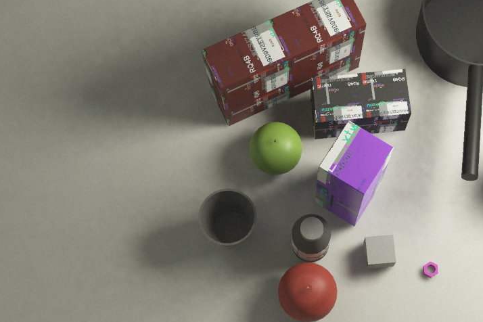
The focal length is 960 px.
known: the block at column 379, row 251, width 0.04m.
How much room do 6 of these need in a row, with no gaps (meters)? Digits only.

0.24

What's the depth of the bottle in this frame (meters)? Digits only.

1.22

